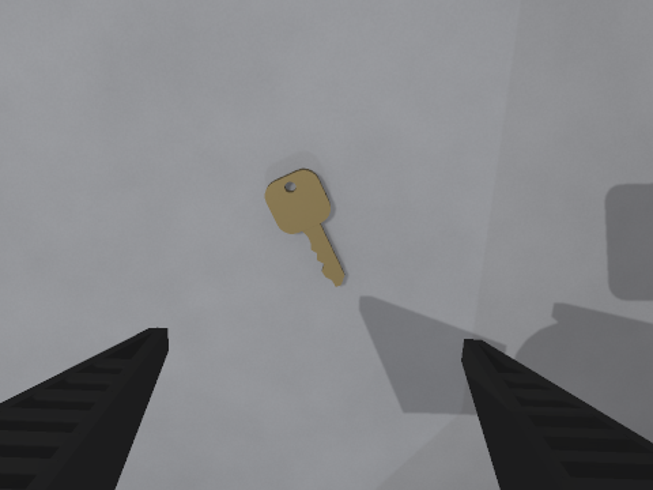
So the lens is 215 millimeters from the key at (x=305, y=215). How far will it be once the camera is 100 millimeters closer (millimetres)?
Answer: 115 millimeters
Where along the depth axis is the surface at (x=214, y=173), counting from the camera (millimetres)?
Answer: 214 millimeters
